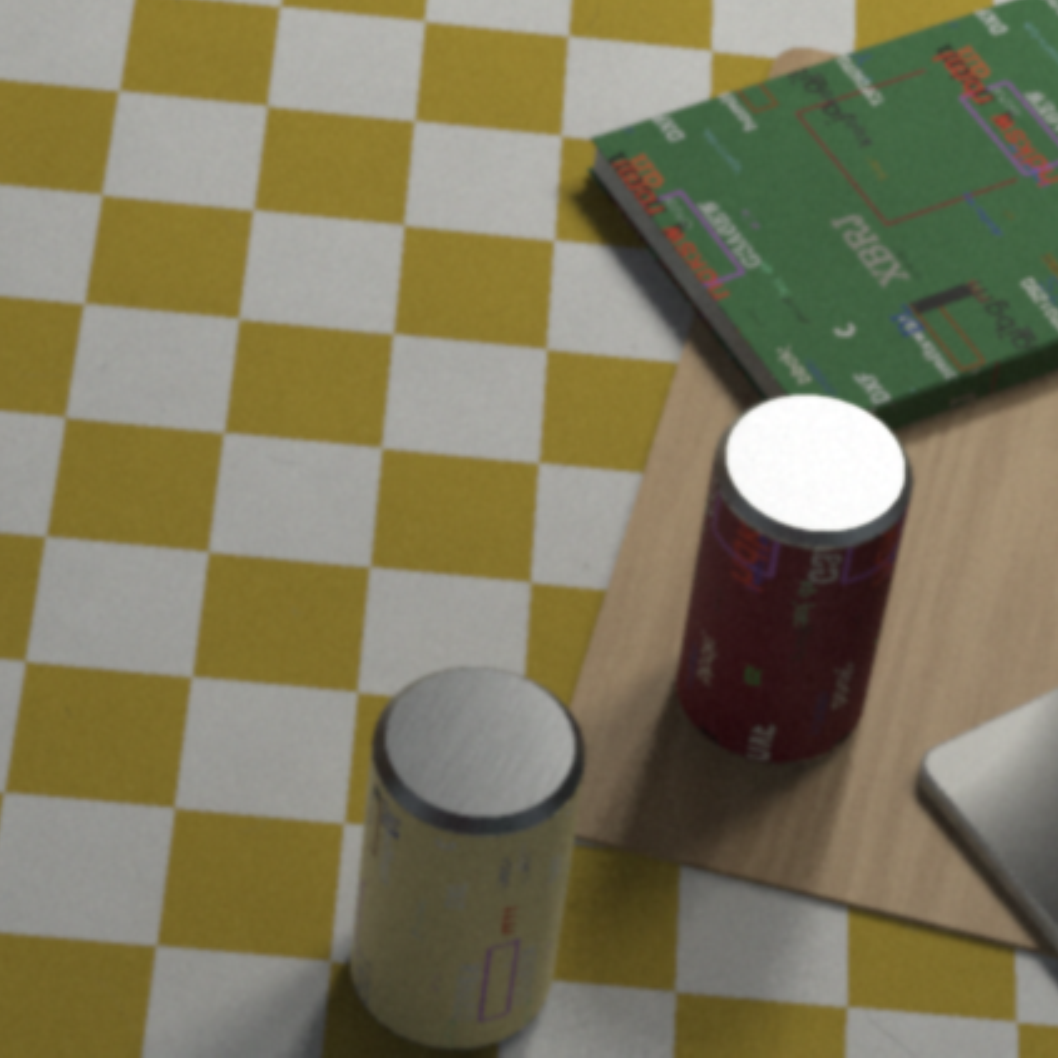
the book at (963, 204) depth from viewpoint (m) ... 1.74
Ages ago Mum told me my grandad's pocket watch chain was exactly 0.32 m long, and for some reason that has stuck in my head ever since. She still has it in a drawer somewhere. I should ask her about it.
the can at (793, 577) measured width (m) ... 0.06
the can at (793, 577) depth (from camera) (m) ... 1.5
